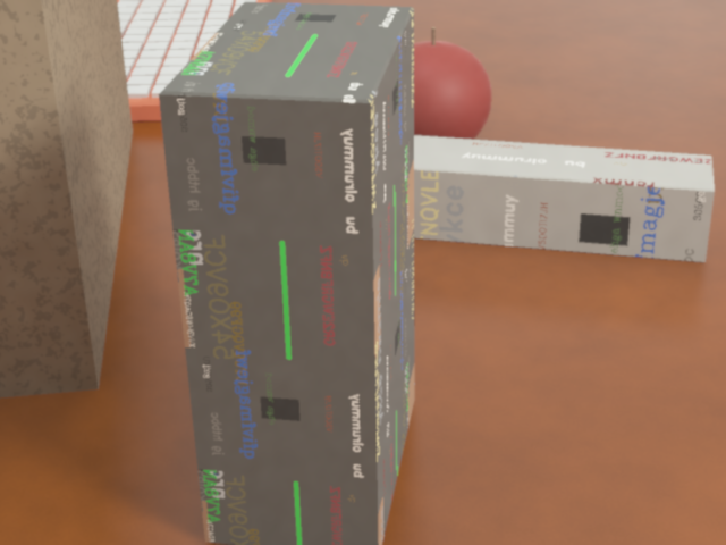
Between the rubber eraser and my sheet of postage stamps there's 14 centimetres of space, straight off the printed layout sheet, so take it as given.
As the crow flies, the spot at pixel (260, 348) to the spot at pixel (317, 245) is 4.2 centimetres.
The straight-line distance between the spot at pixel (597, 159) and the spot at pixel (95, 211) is 25.2 centimetres.
